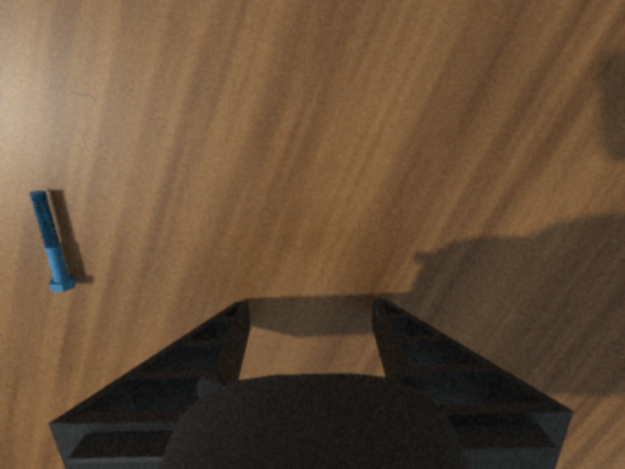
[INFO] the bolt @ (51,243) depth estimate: 102 mm.
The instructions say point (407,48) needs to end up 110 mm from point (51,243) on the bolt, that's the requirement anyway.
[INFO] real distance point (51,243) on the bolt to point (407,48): 117 mm.
